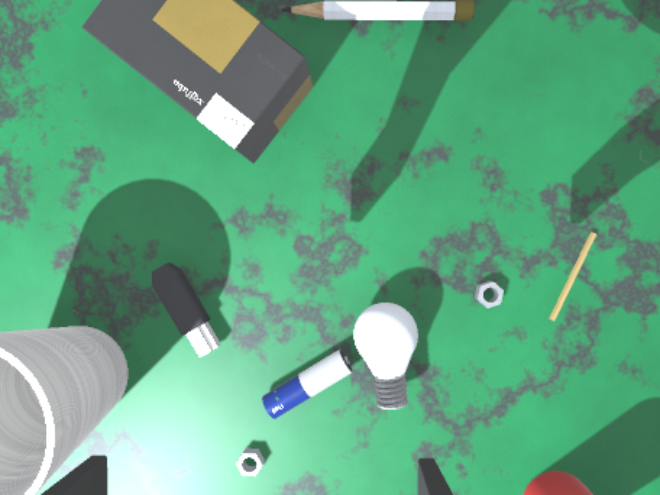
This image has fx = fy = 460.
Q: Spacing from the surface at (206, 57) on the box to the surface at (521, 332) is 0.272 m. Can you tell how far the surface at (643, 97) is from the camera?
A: around 0.316 m
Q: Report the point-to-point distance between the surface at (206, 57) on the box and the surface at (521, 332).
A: 0.272 m
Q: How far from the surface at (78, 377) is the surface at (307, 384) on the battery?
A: around 0.137 m
